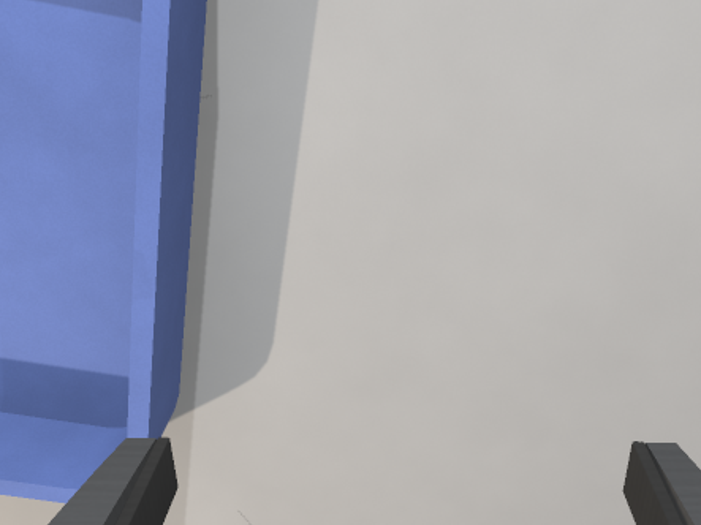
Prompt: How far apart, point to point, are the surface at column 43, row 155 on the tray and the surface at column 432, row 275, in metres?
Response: 0.14 m

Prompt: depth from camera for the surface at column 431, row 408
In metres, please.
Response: 0.26 m

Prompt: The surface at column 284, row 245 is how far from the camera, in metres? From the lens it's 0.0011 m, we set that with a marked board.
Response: About 0.24 m, going by the photo. Is 0.0011 m a typo?

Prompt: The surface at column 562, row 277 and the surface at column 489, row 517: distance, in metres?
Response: 0.12 m

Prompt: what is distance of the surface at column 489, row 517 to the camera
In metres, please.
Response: 0.28 m

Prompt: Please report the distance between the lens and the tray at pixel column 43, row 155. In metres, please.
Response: 0.22 m

